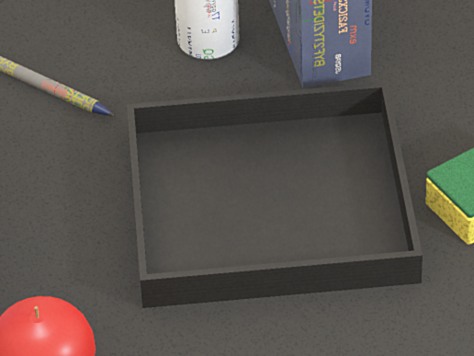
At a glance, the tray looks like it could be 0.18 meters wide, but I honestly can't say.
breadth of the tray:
0.21 meters
